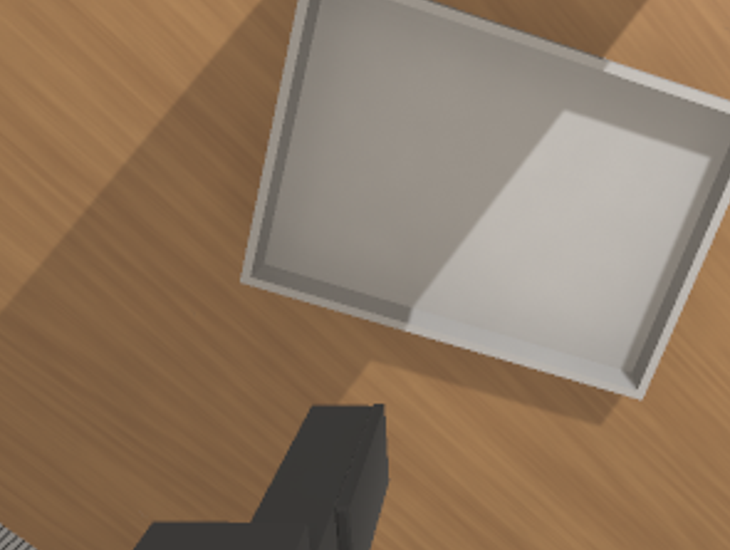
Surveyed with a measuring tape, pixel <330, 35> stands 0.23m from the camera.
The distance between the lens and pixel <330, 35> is 0.23m.
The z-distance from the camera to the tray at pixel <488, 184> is 0.24m.
